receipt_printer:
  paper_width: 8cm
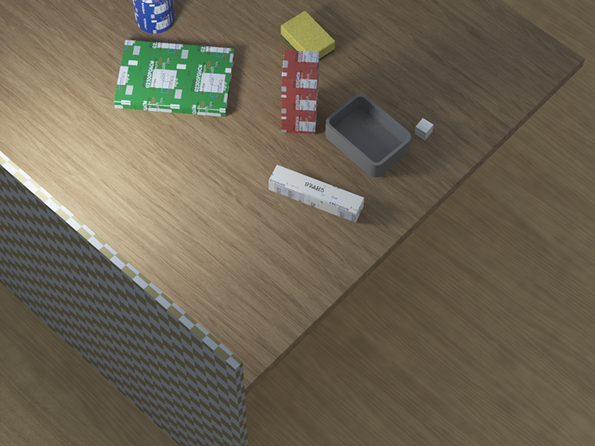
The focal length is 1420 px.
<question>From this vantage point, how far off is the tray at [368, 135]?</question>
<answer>about 307cm</answer>
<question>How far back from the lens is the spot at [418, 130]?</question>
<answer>about 306cm</answer>
